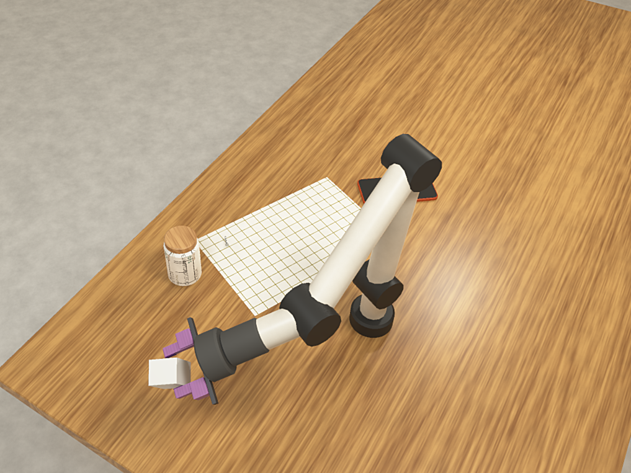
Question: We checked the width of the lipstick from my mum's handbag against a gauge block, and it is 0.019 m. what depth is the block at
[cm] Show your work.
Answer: Physical span ~ 3.9 cm
Opposite edges: (169, 358), (169, 388)
Span in pixels = 388 - 358 = 30 px
Focal length ~ 690 px
Distance = focal length * physical span / span in pixels = 690 * 3.9 / 30 = 89.7 cm
